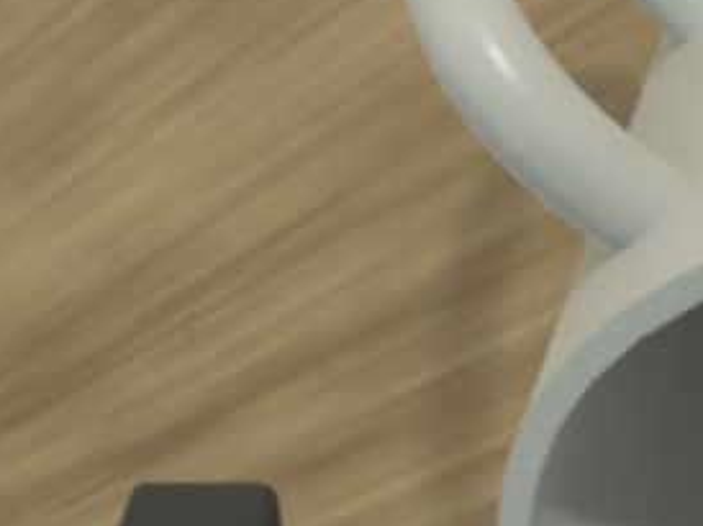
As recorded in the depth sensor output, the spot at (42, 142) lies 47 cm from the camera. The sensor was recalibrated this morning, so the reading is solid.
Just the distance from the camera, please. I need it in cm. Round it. From what you told me, 47 cm.
